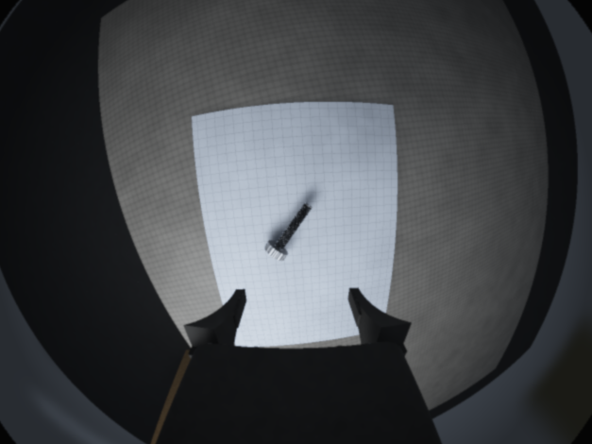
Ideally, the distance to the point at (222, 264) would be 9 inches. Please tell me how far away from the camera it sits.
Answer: 11 inches.
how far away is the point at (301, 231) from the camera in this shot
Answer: 11 inches.
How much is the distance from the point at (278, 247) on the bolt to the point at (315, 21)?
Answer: 12 inches.
